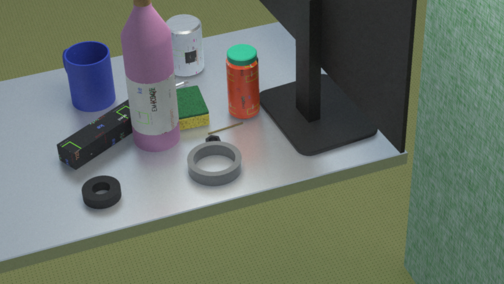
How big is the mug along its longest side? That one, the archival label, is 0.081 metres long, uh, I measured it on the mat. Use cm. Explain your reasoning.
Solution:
Depth ≈ 193.4 cm
Edge pixels: (84, 41), (94, 111)
Apparent span = √((94 − 84)² + (111 − 41)²) = 71 px
Focal length ≈ 990 px
True span = depth × apparent span ÷ focal length = 193.4 × 71 ÷ 990 = 13.9 cm
